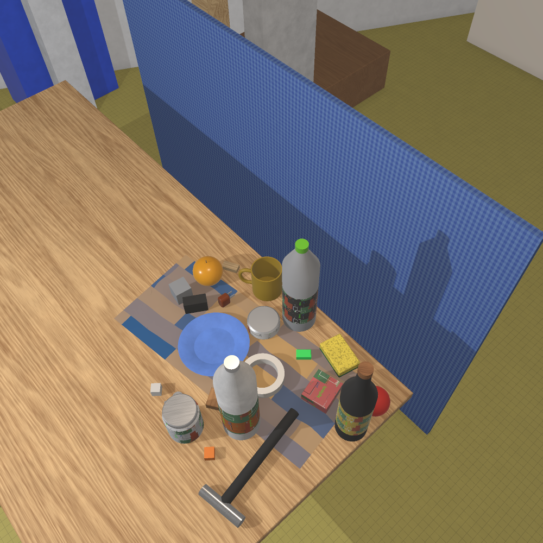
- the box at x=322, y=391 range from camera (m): 1.34
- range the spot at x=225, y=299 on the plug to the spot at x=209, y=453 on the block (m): 0.4
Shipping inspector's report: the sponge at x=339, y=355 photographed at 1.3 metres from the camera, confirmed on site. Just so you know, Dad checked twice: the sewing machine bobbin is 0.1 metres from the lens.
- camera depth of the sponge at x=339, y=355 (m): 1.3
